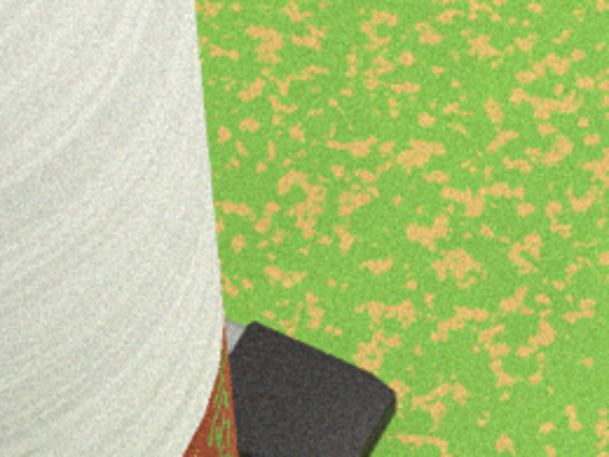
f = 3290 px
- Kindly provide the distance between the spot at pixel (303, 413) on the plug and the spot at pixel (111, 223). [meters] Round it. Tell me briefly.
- Roughly 0.23 meters in a straight line.
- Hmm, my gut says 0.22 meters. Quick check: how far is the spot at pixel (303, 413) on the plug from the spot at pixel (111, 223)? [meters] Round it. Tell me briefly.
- 0.23 meters
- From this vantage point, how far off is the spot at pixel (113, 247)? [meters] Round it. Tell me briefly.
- Estimated at 0.39 meters.
